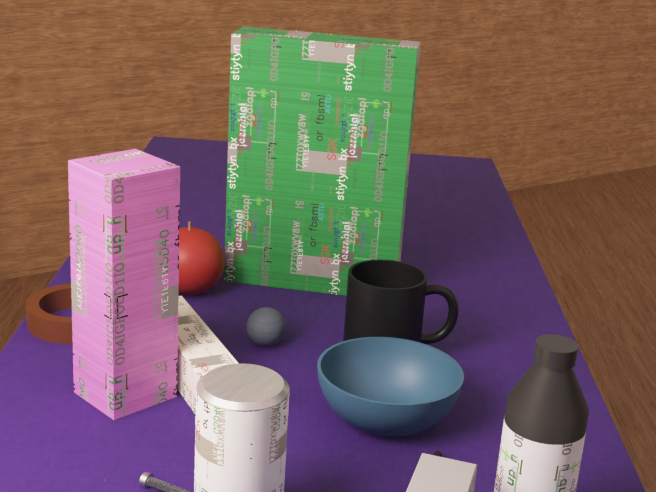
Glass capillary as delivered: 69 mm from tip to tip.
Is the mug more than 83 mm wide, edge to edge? yes
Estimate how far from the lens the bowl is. ~985 mm
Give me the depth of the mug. ~1000 mm
